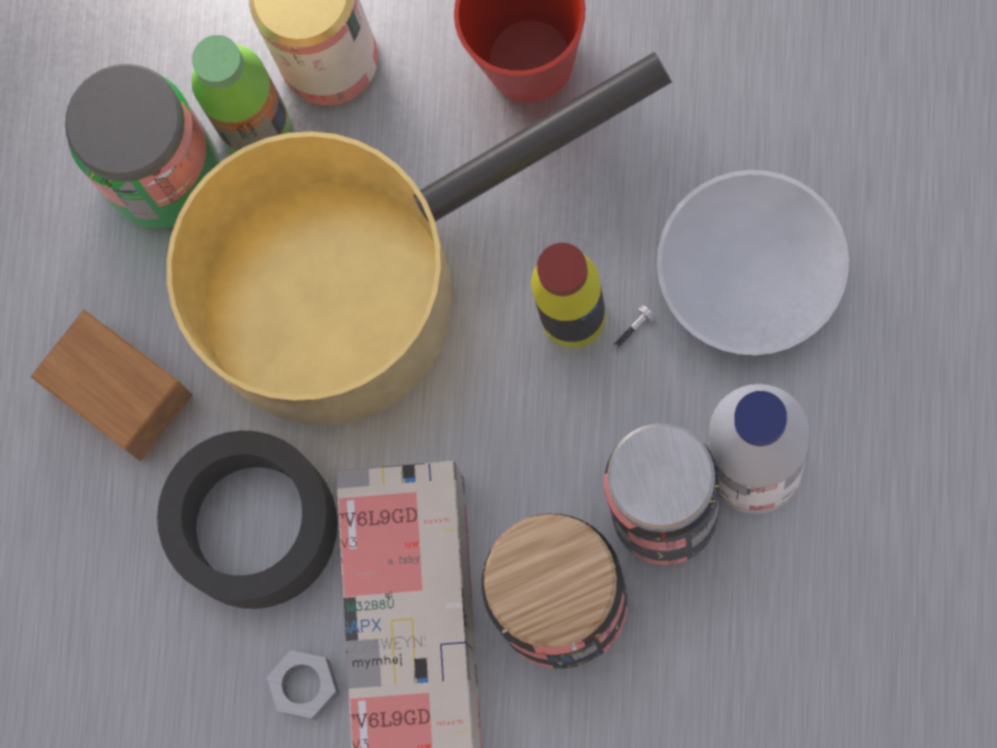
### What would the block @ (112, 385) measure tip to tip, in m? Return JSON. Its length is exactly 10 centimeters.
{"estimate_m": 0.1}

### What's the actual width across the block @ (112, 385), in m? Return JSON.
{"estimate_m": 0.06}

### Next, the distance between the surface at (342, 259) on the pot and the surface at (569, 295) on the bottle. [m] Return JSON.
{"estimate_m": 0.22}

